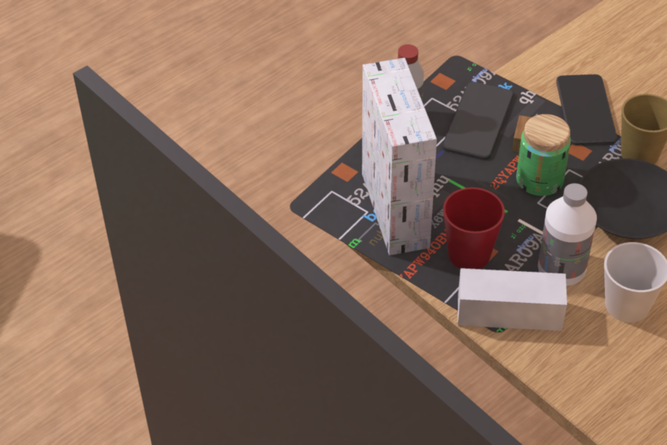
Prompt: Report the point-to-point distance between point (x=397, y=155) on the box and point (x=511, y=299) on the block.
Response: It comes to 0.24 meters.

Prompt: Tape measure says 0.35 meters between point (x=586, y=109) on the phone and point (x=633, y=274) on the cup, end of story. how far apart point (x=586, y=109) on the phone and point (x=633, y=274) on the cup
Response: It comes to 0.35 meters.

